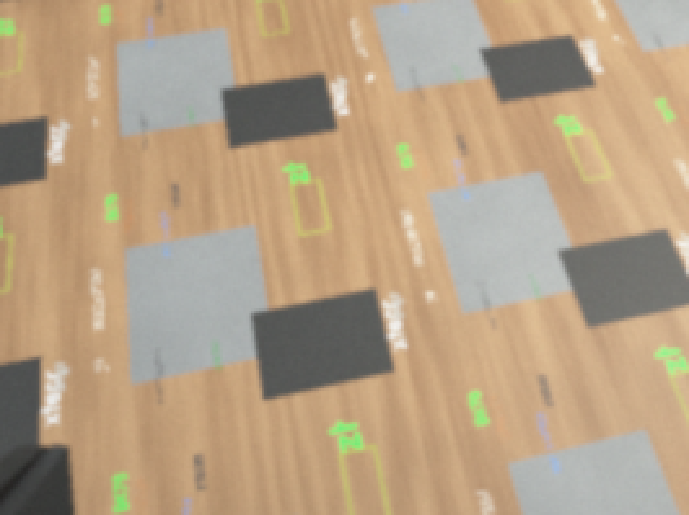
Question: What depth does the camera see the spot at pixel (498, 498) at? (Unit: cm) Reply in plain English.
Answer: 43.7cm, roughly.

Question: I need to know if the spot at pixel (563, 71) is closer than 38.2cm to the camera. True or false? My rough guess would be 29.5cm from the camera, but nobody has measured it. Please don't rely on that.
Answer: false

